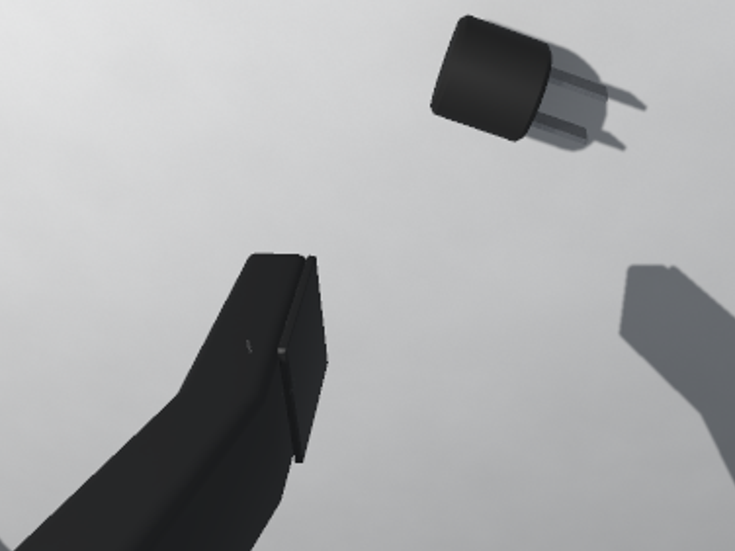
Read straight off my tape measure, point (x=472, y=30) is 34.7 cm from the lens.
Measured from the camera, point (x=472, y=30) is 34.7 cm away.
